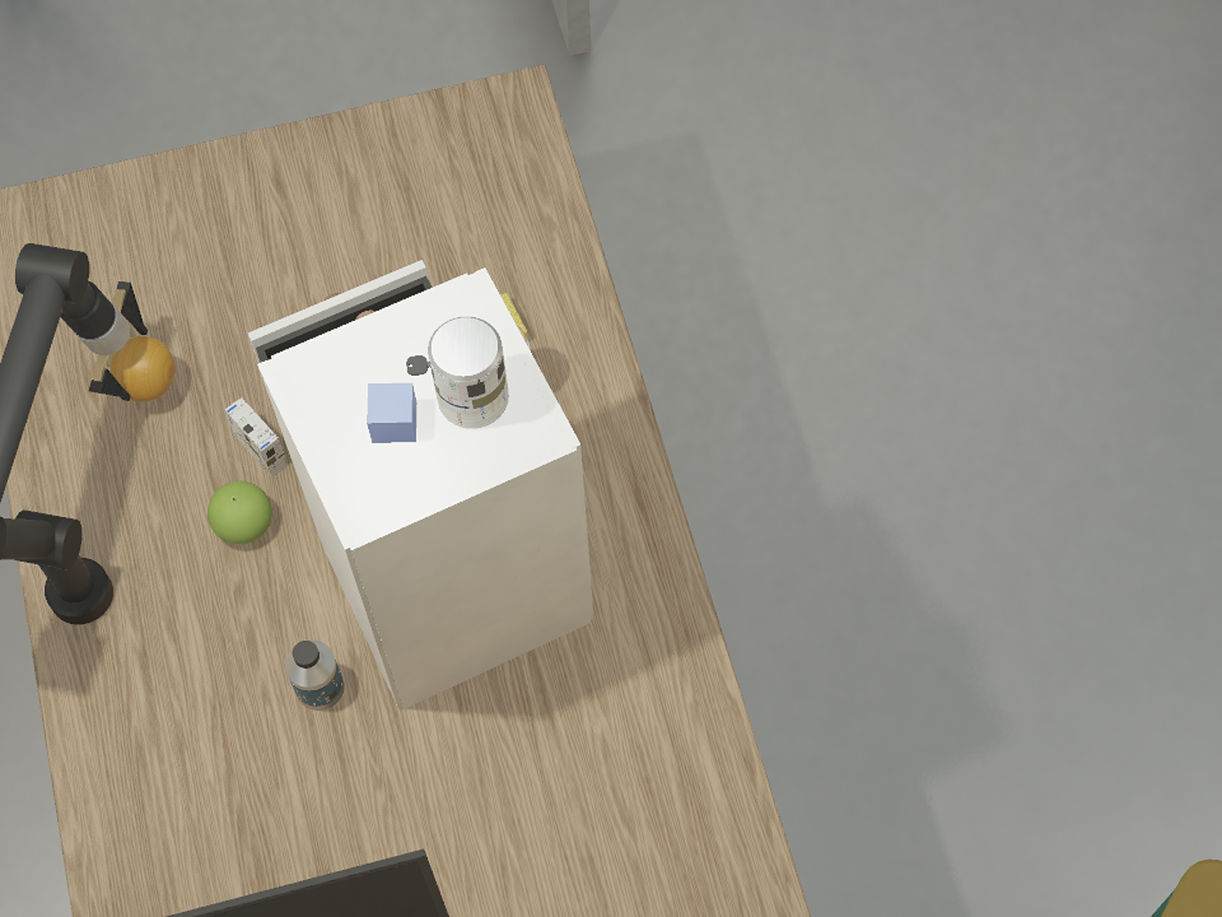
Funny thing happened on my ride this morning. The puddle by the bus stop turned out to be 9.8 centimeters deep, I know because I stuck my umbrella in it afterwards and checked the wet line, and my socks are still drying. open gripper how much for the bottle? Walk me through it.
Distance ≈ 243.7 cm
Opposite edges: (292, 686), (336, 664)
Apparent span = sqrt((336 - 292)^2 + (686 - 664)^2) = 49 px
Focal length ≈ 2080 px
Actual span = distance * apparent span / focal length = 243.7 * 49 / 2080 = 5.7 cm
